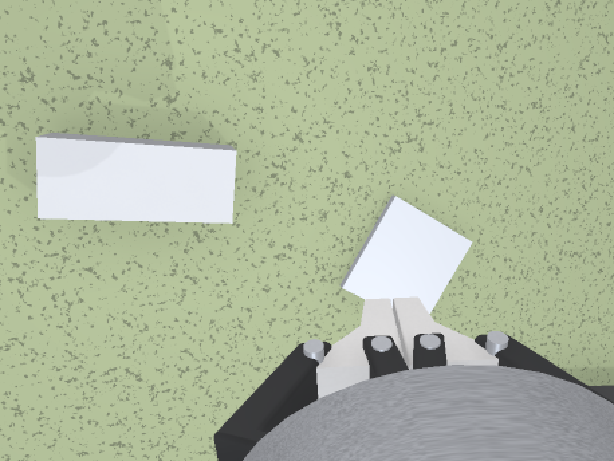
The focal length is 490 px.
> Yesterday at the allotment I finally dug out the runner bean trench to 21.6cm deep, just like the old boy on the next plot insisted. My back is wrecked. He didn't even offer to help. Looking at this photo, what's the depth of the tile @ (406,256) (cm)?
25cm
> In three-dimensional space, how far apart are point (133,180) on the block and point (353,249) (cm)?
11cm
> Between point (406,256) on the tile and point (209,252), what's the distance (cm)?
9.8cm
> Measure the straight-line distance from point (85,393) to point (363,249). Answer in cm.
14.5cm
